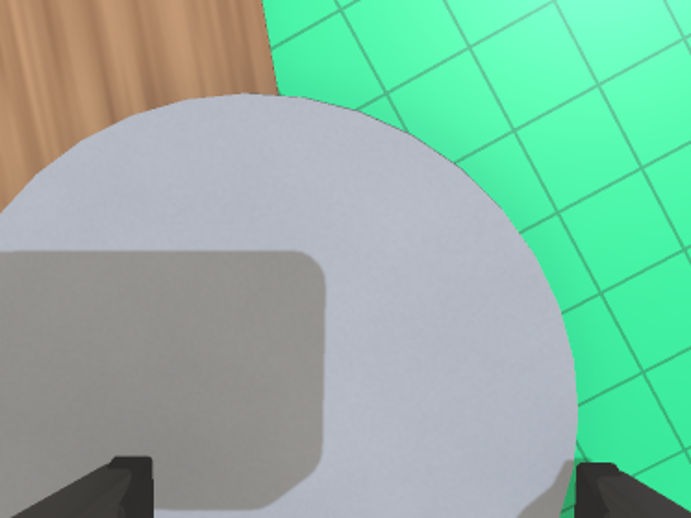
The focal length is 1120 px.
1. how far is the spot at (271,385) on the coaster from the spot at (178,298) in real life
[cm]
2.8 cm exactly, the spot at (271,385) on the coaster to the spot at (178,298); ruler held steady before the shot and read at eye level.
2.8 cm
